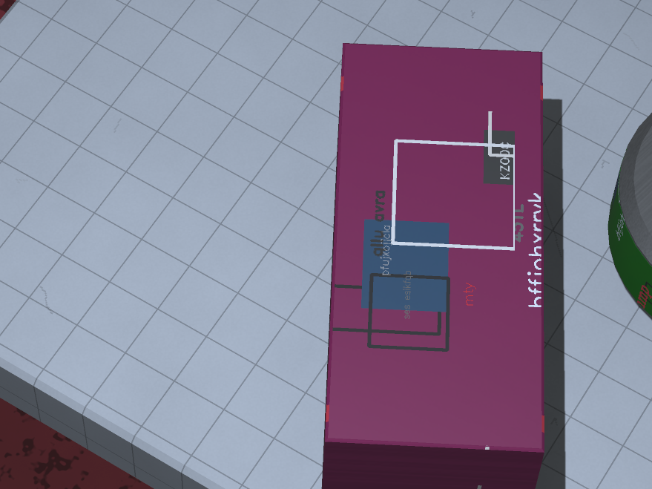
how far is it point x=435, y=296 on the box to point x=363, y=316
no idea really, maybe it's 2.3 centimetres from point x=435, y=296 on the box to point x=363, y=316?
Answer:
2.2 centimetres.
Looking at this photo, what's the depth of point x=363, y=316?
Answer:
66.6 centimetres.
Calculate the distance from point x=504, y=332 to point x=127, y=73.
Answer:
18.7 centimetres.
